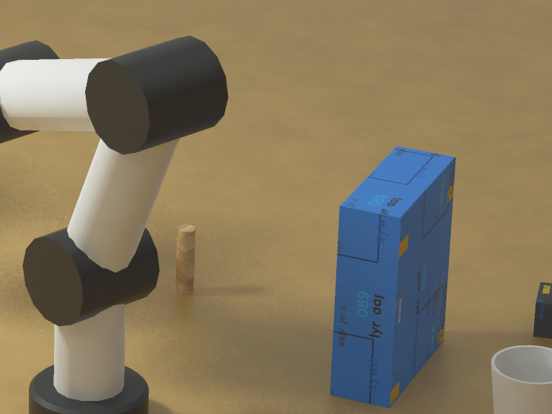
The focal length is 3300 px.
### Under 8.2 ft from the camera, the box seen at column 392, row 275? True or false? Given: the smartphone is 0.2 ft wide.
false

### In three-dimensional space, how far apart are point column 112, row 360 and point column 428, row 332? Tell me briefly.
From point column 112, row 360 to point column 428, row 332 it is 1.1 ft.

